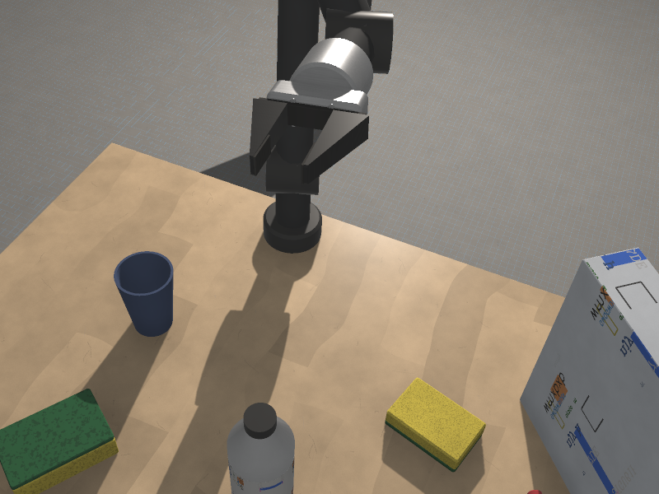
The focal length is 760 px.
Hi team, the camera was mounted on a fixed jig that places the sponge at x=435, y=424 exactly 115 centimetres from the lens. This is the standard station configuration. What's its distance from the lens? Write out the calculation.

Distance = 115.0 cm, as given
There's nothing to calculate: the depth is 115.0 cm.
